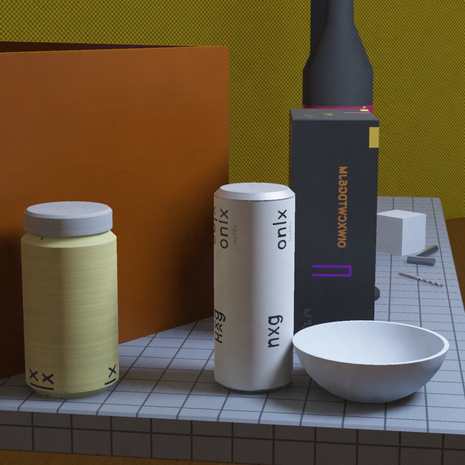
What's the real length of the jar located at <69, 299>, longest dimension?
Estimated 12.9 centimetres.
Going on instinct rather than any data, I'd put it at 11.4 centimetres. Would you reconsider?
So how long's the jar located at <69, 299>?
I make the jar located at <69, 299> about 12.9 centimetres.
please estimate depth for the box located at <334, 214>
I'd estimate 82.7 centimetres.
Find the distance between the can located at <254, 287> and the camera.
Roughly 72.4 centimetres from the viewpoint.
